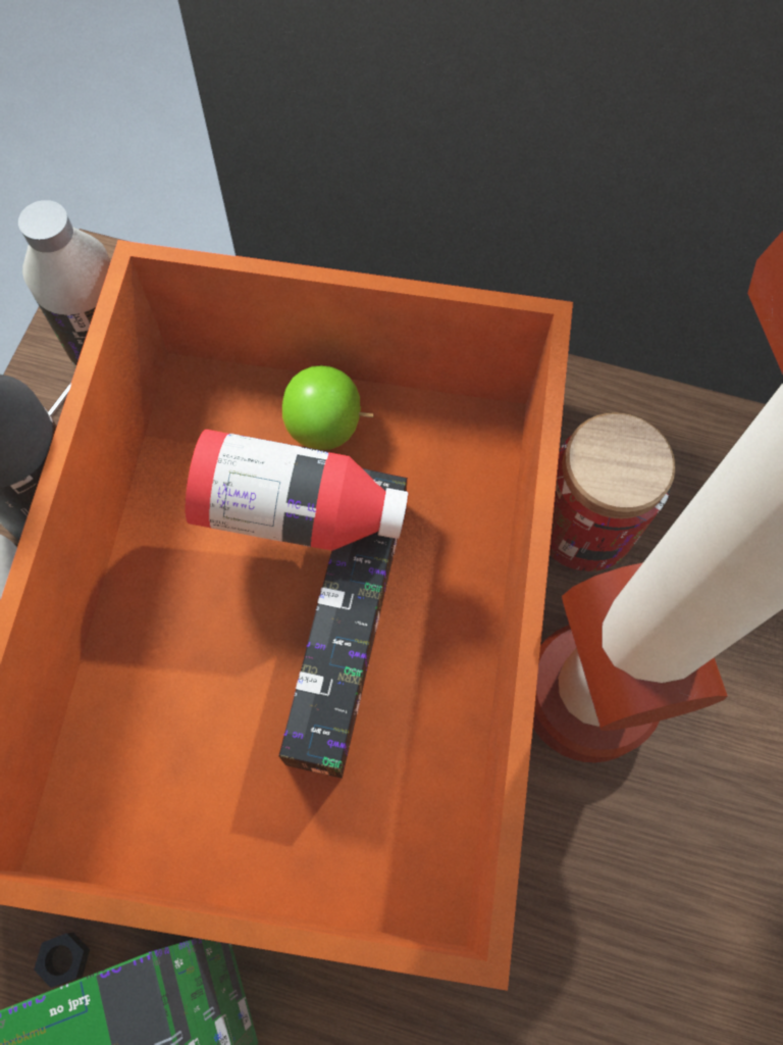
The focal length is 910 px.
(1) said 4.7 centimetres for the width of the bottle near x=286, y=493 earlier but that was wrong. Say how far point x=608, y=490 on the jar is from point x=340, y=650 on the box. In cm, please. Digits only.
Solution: 19.2
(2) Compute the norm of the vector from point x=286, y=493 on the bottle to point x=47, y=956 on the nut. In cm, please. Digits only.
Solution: 30.9
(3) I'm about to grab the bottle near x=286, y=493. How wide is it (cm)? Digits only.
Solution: 5.9
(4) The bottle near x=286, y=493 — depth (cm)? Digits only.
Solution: 54.5
